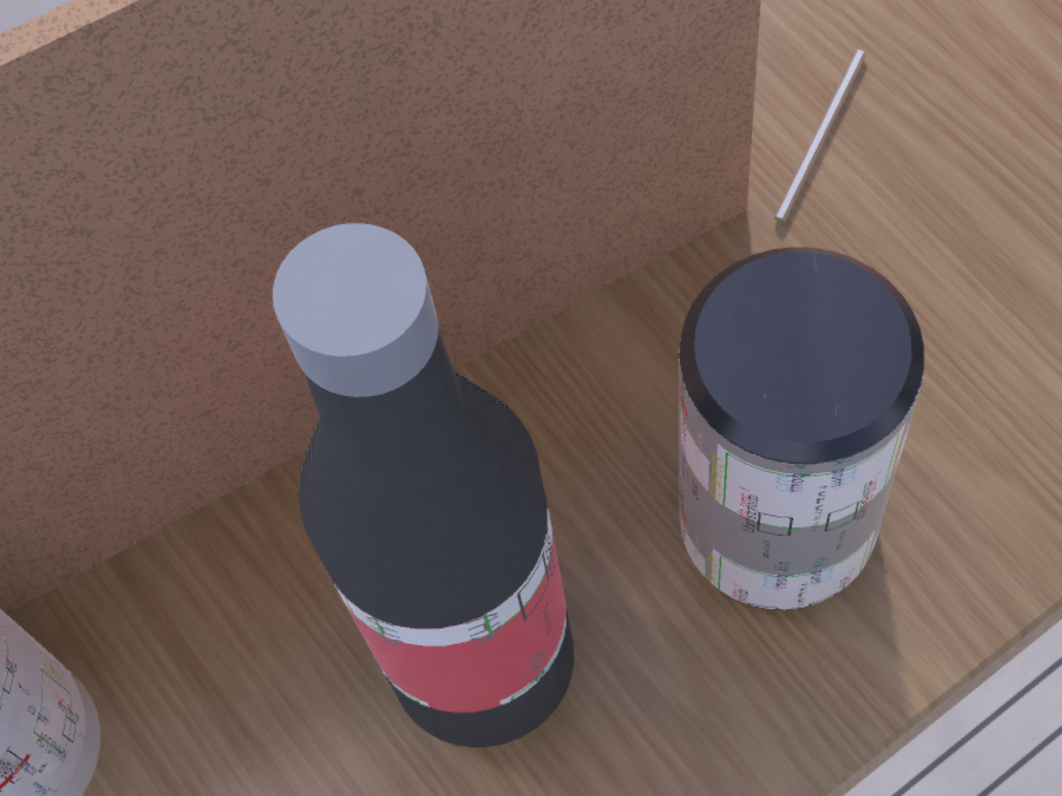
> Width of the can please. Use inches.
2.5 in
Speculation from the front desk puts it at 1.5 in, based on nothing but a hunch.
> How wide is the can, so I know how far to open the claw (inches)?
2.5 in
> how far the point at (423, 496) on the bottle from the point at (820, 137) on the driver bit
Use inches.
11.6 in
